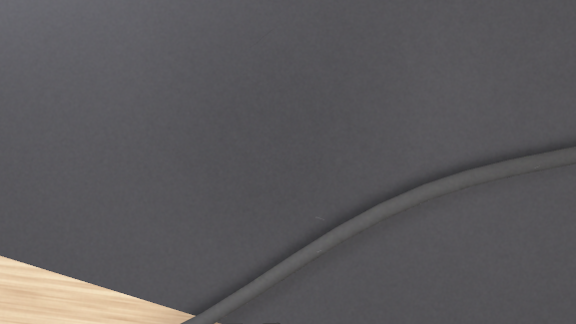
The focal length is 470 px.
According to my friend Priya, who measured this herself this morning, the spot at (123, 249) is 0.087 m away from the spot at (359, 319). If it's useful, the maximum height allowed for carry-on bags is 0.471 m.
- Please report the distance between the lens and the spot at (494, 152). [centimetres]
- The camera is separated from the spot at (494, 152) by 15.1 centimeters.
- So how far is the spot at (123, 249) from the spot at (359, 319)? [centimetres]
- As the crow flies, the spot at (123, 249) to the spot at (359, 319) is 8.7 centimeters.
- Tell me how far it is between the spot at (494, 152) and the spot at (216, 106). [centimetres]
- Straight-line distance, the spot at (494, 152) to the spot at (216, 106): 9 centimeters.
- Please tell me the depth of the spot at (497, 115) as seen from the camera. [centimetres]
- The distance from the camera to the spot at (497, 115) is 14.7 centimeters.
